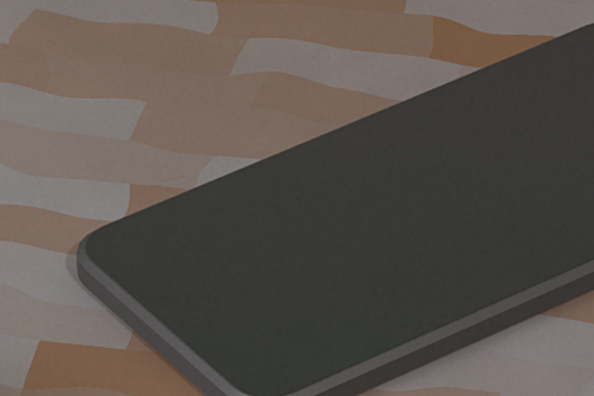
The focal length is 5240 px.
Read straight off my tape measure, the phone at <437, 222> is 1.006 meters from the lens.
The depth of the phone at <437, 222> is 1.006 meters.
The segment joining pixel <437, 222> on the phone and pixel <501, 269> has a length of 0.019 meters.
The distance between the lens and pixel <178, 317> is 0.982 meters.
